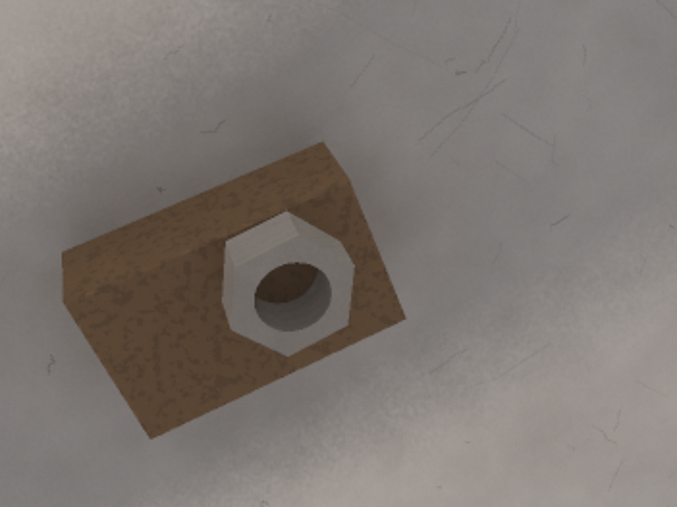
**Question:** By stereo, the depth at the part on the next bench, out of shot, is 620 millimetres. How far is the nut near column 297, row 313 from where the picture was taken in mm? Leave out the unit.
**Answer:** 290

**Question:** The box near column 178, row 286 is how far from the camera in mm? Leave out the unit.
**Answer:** 287

